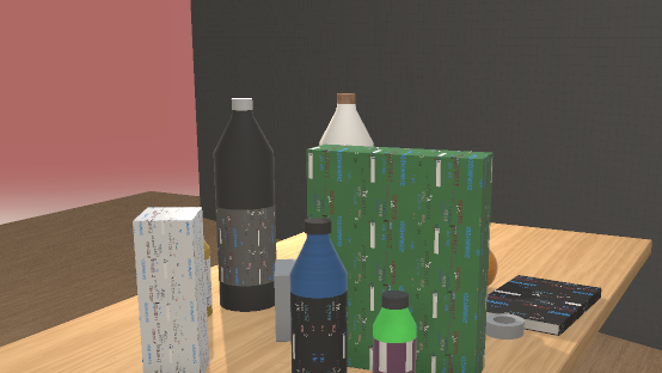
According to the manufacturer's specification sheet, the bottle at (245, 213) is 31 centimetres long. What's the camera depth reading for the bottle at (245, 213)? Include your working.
True span = 31.0 cm, as given
Edge pixels: (242, 98), (247, 311)
Span in pixels = sqrt((247 - 242)^2 + (311 - 98)^2) = 213 px
Focal length ≈ 800 px
Distance = focal length * true span / span in pixels = 800 * 31.0 / 213 = 116.4 cm
